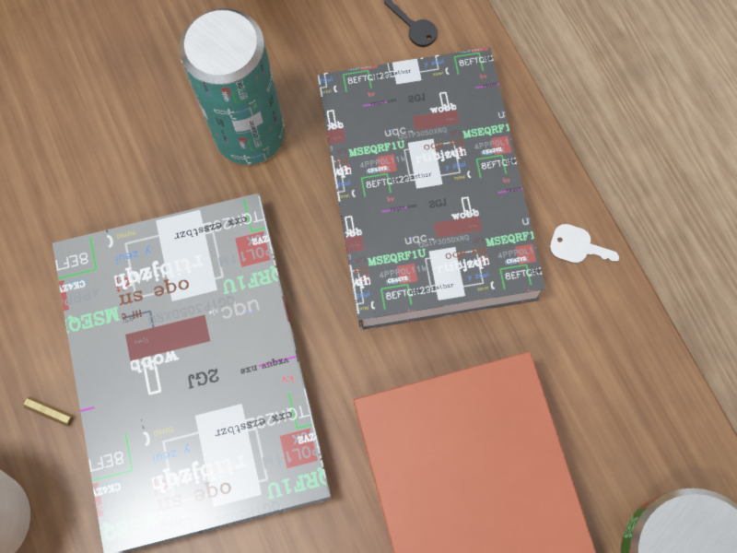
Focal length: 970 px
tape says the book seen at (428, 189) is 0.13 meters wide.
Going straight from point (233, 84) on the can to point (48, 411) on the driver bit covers 0.263 meters.
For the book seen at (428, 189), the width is 0.13 meters.
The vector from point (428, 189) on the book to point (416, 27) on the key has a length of 0.149 meters.
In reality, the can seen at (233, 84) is 0.052 meters wide.
